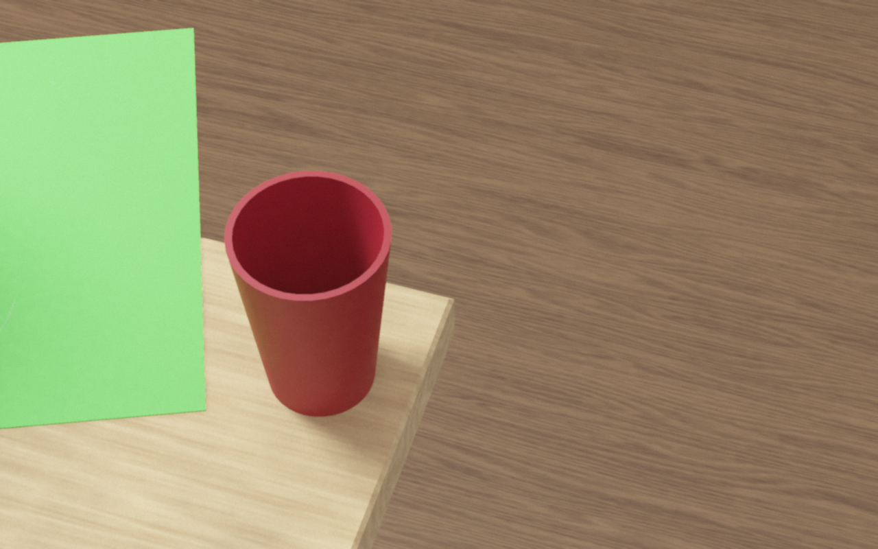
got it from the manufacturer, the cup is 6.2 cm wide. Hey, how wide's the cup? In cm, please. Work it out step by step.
Actual span ~ 6.2 cm (as stated)
So the width is 6.2 cm.
